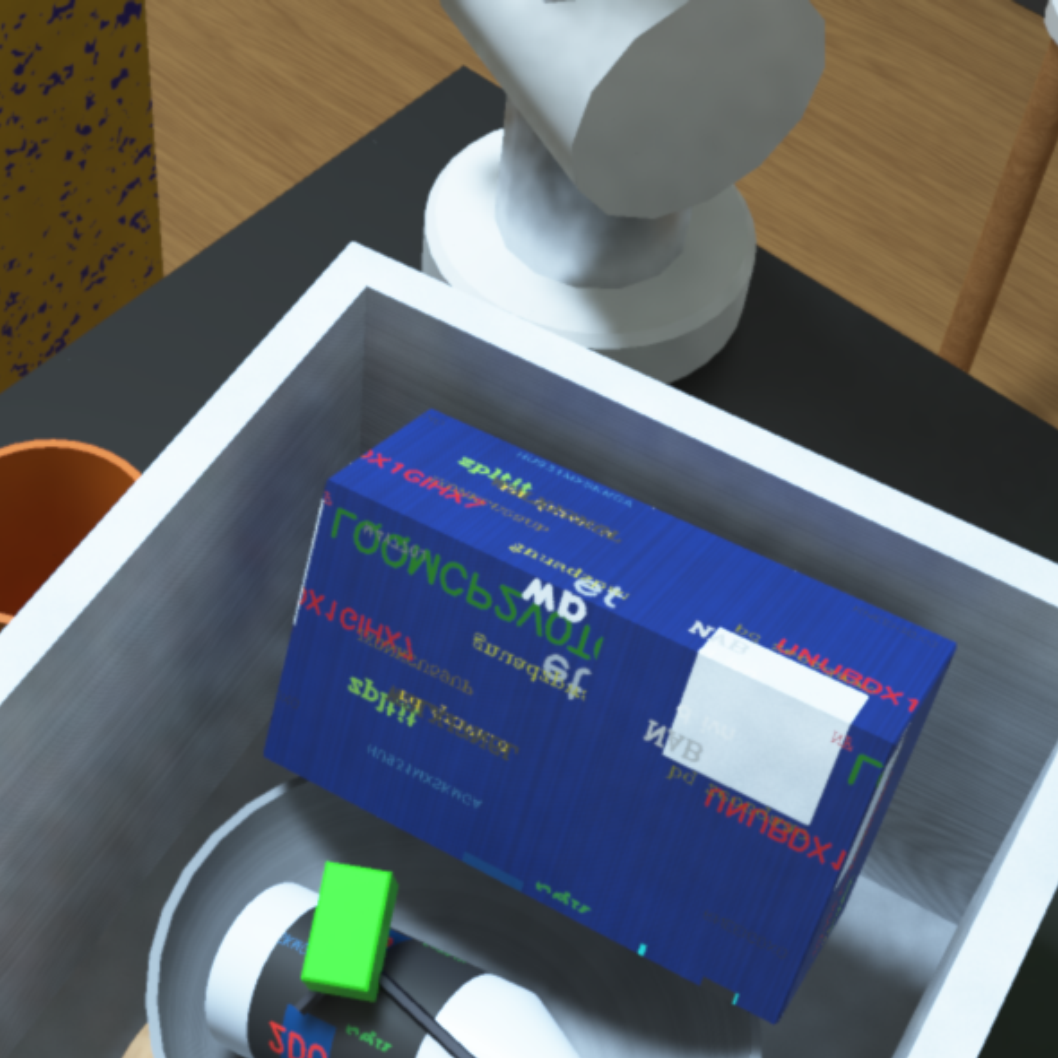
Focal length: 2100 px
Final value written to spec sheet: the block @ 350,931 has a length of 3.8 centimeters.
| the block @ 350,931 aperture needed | 2.3 centimeters. |
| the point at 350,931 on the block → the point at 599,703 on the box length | 10.3 centimeters. |
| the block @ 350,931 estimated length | 3.8 centimeters. |
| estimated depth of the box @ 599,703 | 64.6 centimeters. |
